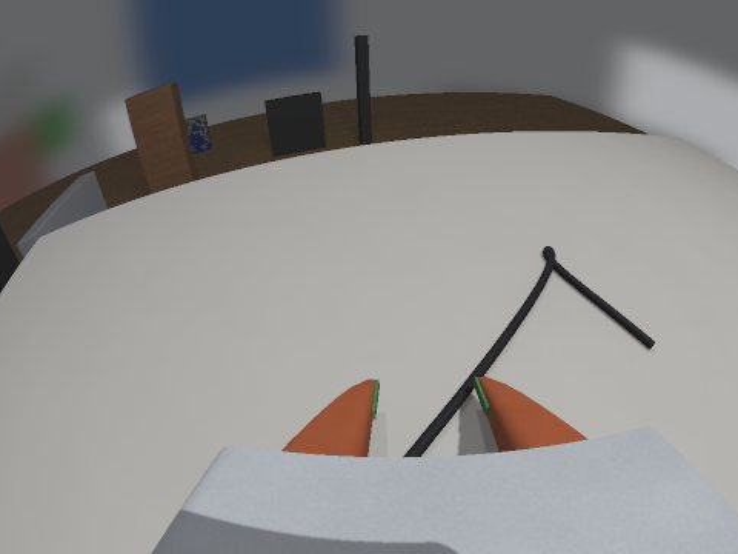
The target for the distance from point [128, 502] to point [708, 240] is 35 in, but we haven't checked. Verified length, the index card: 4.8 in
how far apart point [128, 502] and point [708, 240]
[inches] ~20.8 in.
